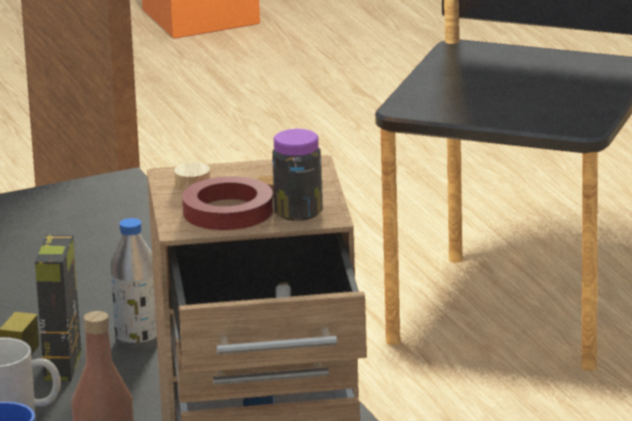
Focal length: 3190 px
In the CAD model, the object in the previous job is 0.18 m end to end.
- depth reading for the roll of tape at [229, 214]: 3.95 m
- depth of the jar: 3.95 m
